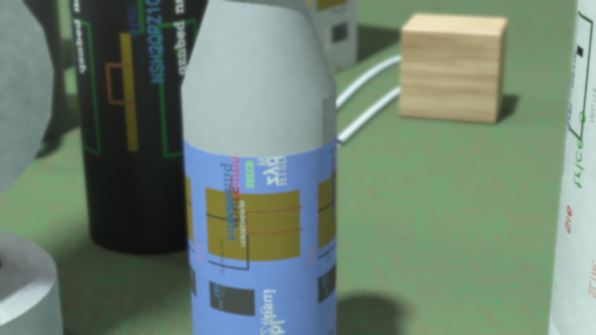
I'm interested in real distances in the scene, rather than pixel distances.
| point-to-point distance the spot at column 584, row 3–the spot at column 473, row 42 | 33 cm. |
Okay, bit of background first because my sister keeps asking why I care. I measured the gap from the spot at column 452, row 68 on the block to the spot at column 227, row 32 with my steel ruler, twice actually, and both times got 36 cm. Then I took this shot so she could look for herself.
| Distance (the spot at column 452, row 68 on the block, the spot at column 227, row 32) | 36 cm. |
